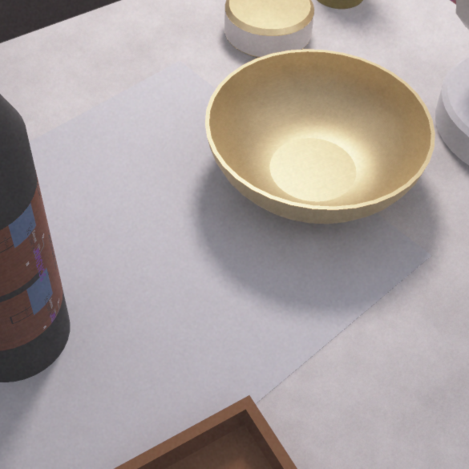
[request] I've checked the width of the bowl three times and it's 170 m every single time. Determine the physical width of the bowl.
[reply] I think there's been a mix-up: it looks like 174 mm, not 170 m.
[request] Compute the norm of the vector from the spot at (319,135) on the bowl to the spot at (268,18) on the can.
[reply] about 132 mm
